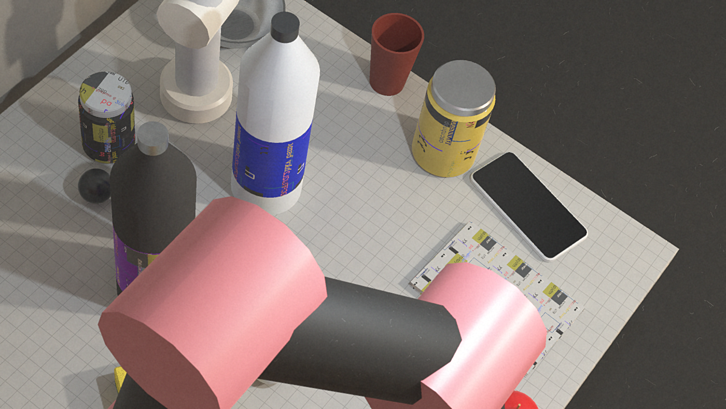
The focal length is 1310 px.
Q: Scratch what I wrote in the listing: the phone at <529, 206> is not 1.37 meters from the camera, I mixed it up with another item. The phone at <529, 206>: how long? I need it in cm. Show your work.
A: Distance from the camera: about 165.2 cm
Edges: (488, 162), (569, 249)
Apparent size = sqrt((569 - 488)^2 + (249 - 162)^2) = 119 px
Actual size = distance from the camera * apparent size / focal length = 165.2 * 119 / 1310 = 15.0 cm
